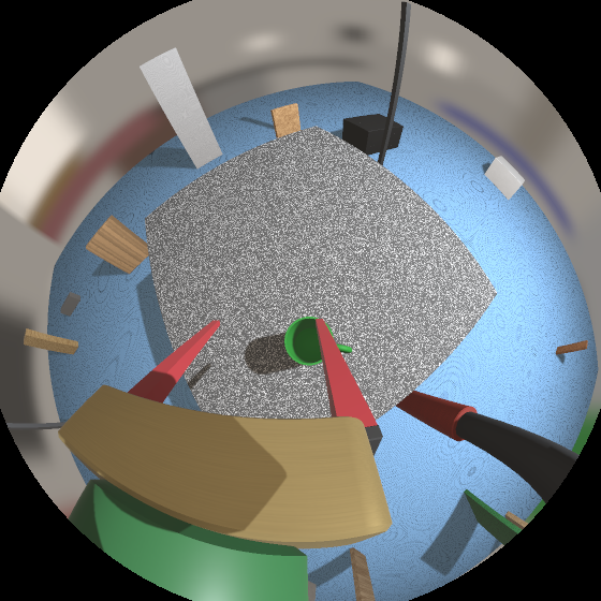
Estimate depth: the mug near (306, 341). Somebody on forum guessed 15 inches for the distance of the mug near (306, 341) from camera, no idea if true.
About 15.5 inches.
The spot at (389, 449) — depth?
About 35.5 inches.
